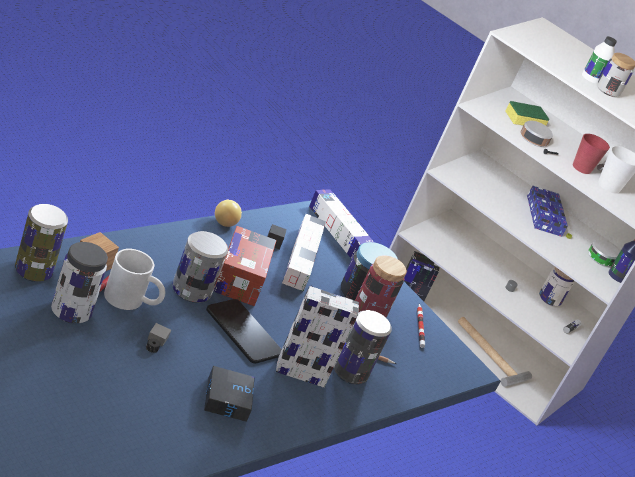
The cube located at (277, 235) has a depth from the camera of 7.9 feet.
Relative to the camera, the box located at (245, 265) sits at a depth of 7.3 feet.
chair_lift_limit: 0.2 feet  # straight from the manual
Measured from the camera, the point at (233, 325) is 7.1 feet away.
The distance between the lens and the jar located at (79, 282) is 6.5 feet.
